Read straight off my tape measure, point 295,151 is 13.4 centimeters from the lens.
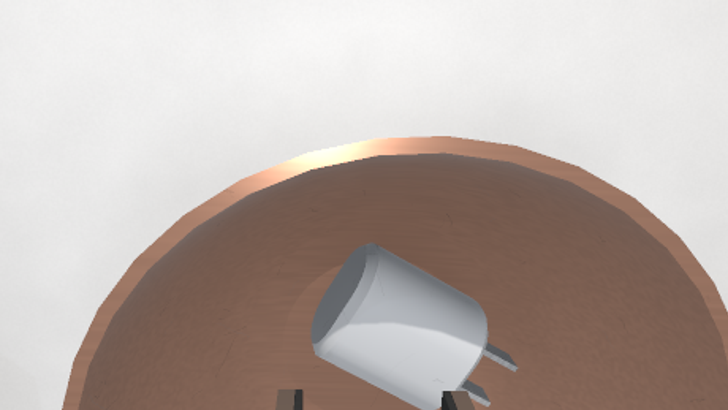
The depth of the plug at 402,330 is 11.9 centimeters.
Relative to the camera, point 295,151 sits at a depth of 13.4 centimeters.
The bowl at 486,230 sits 13.3 centimeters from the camera.
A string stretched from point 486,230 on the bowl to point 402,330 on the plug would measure 3.6 centimeters.
